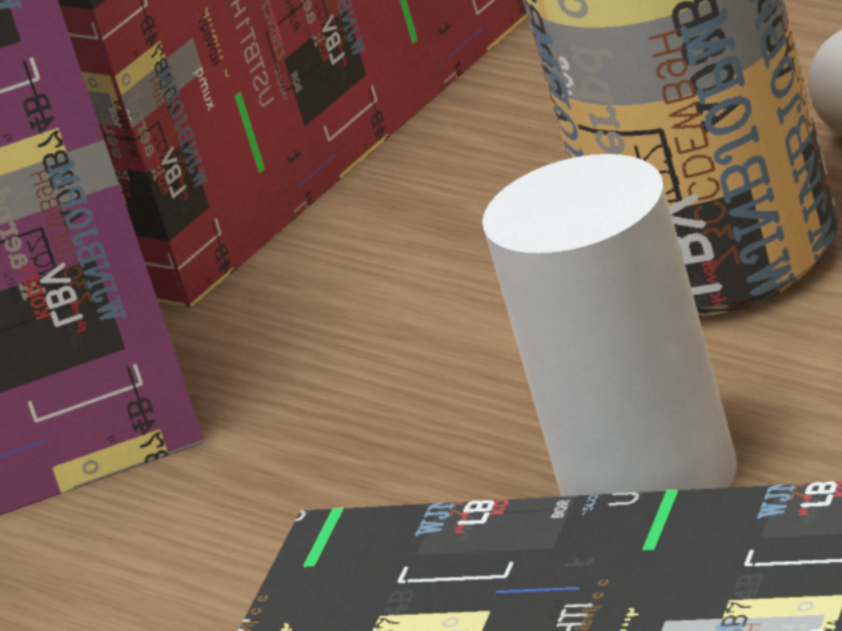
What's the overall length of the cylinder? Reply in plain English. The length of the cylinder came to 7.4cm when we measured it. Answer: From what you told me, 7.4cm.
